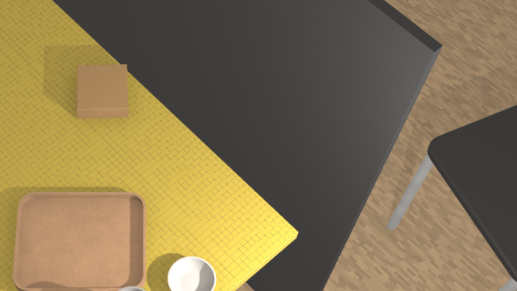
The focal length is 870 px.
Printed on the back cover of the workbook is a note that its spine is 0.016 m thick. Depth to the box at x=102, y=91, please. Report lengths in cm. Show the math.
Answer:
Real span: about 9.6 cm
Endpoints: (77, 92), (127, 90)
Span in the image = sqrt((127 - 77)^2 + (92 - 90)^2) = 50 px
Distance from the camera = focal length * real span / span in the image = 870 * 9.6 / 50 = 167.0 cm
